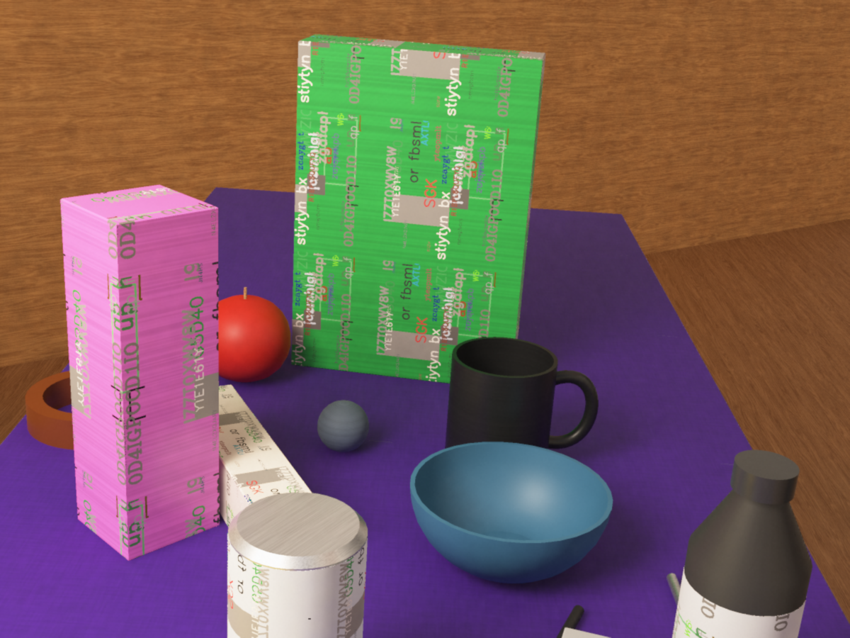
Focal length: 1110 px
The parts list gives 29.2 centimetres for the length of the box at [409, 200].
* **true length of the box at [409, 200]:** 29.2 centimetres
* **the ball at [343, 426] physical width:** 3.9 centimetres
